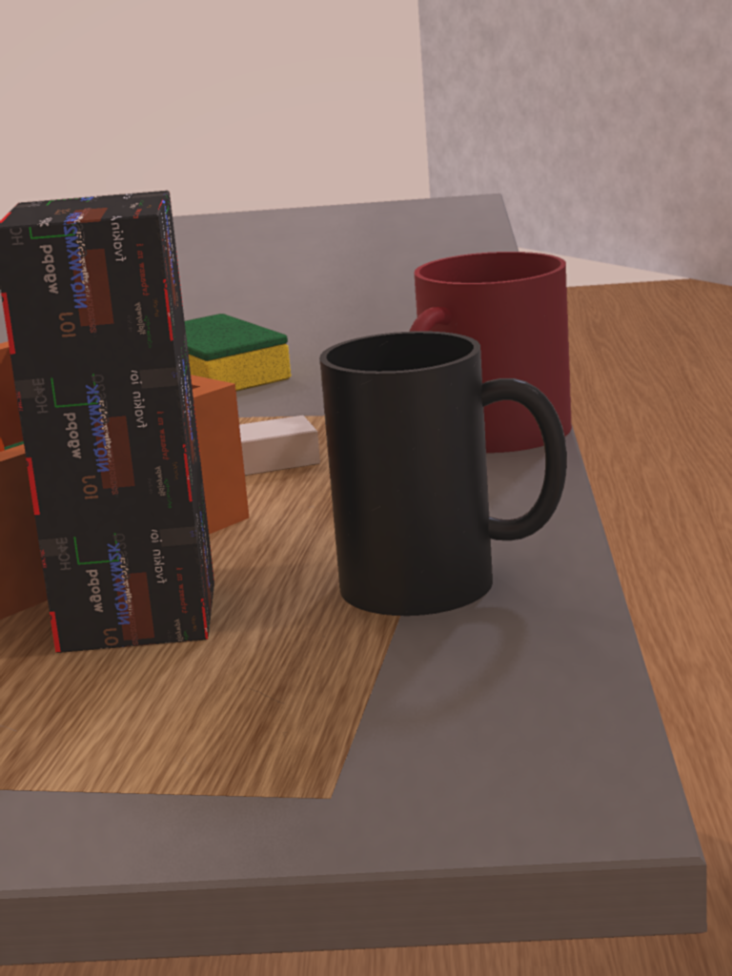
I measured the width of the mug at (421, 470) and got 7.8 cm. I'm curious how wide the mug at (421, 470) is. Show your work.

True size = 7.8 cm (given)
Answer: 7.8 cm
